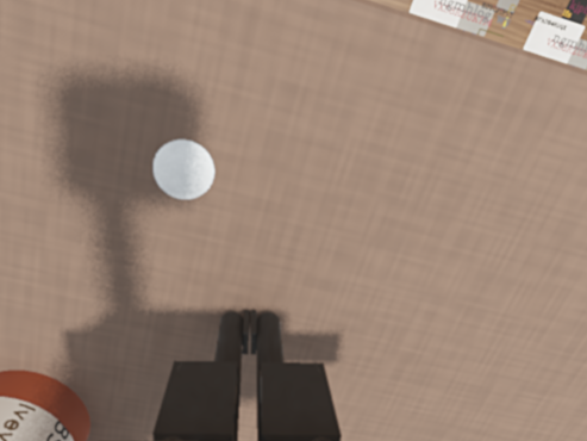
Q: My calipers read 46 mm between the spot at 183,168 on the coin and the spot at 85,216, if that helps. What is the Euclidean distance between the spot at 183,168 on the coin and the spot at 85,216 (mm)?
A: 46 mm
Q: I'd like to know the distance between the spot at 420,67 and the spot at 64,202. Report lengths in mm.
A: 145 mm
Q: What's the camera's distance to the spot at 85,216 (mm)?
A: 140 mm
